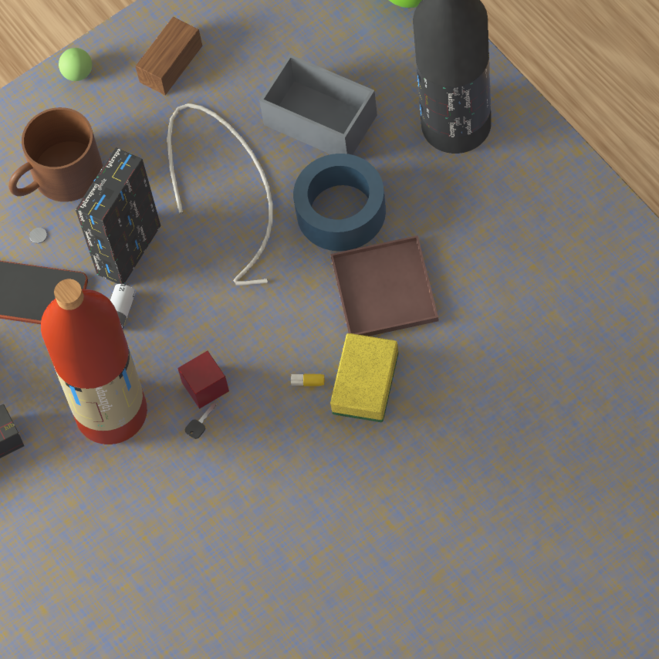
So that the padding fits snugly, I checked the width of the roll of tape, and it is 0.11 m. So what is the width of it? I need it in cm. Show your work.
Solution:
True size = 11.0 cm, as given
So the width is 11.0 cm.
